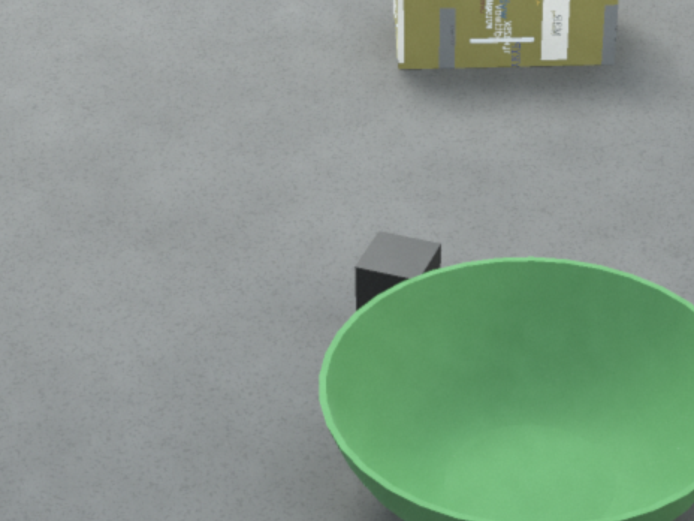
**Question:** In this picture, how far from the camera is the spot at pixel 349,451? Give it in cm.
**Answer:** 80.1

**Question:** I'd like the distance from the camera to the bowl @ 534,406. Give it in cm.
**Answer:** 90.5

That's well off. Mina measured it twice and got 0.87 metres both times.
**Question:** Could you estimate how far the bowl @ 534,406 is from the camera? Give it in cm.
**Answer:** 87

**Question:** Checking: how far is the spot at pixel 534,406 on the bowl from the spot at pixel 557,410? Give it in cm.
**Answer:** 1

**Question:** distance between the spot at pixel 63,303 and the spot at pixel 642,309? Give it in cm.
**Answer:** 28.1

